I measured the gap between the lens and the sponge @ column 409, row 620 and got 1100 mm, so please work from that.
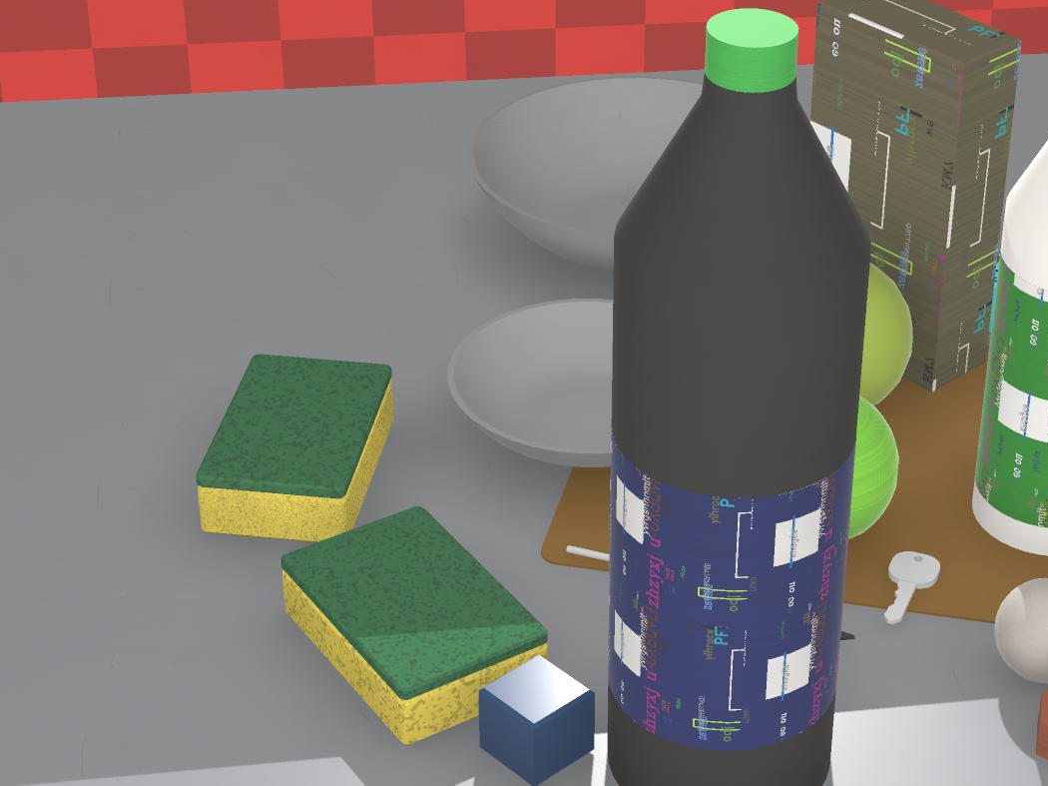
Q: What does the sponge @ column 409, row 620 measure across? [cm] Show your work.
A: Distance from the camera ≈ 110.0 cm (given)
Edges: (340, 673), (473, 556)
Size in pixels = √((473 - 340)² + (673 - 556)²) = 177 px
Focal length ≈ 2450 px
Real size = distance from the camera × size in pixels / focal length = 110.0 × 177 / 2450 = 7.9 cm
